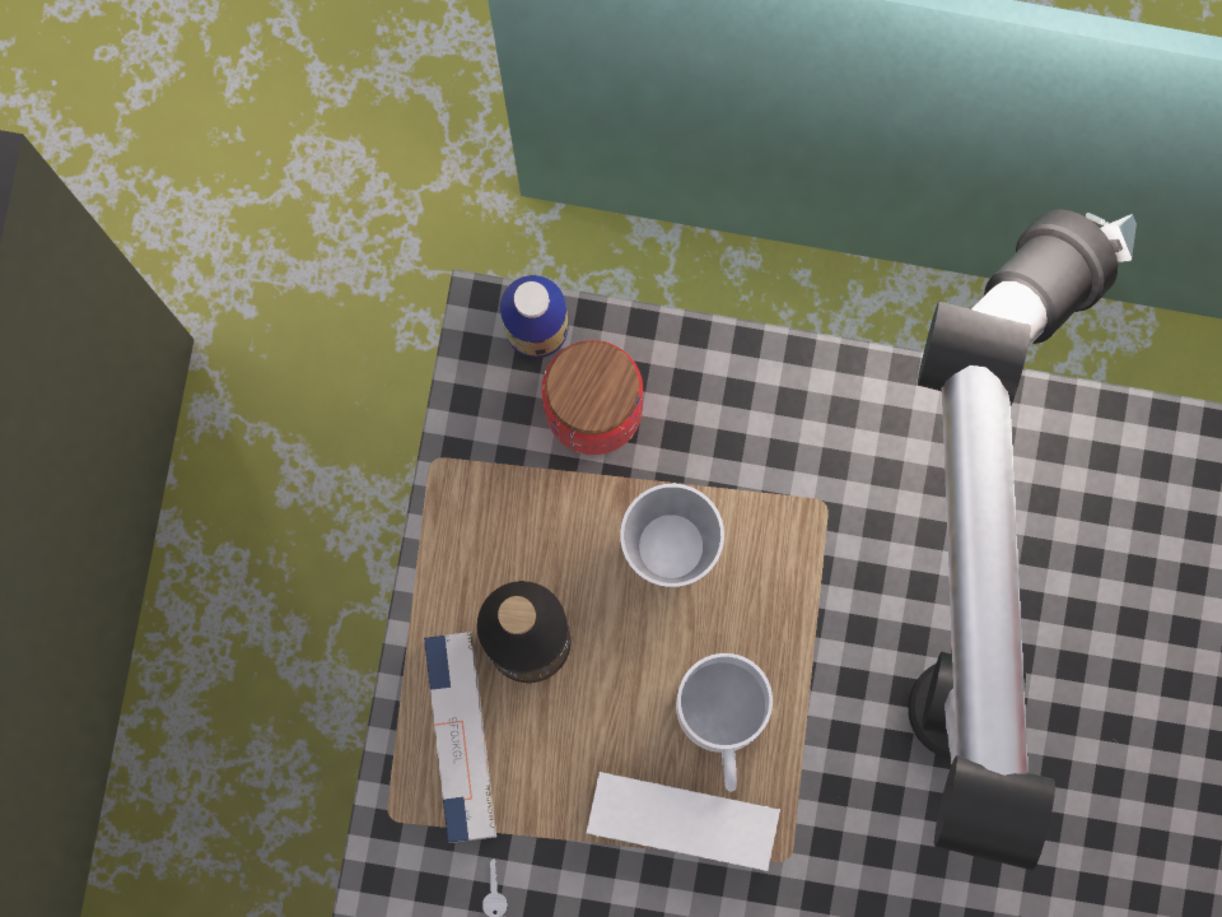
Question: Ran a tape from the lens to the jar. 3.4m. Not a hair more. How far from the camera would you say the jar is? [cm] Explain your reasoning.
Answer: Depth ≈ 340.0 cm (from the question)
Answer: 340.0 cm
